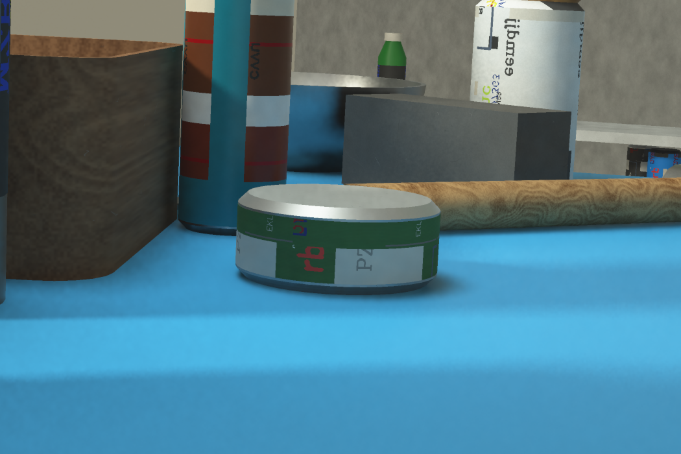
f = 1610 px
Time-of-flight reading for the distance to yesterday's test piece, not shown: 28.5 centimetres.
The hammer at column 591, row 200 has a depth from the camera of 86.1 centimetres.
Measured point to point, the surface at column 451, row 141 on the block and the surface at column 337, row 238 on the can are 32.9 centimetres apart.
